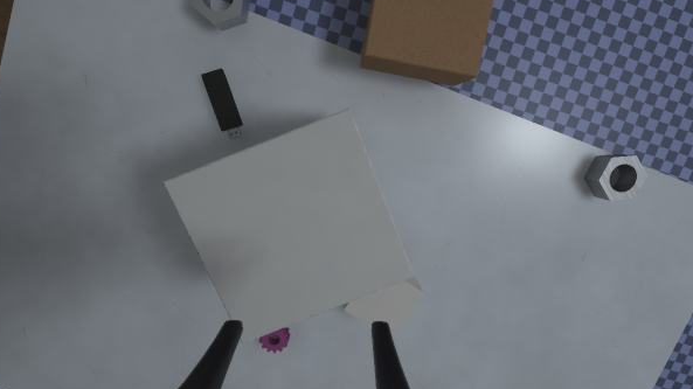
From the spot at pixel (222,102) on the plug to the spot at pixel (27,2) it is 0.141 m.
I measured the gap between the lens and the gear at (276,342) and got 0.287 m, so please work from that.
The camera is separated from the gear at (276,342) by 0.287 m.
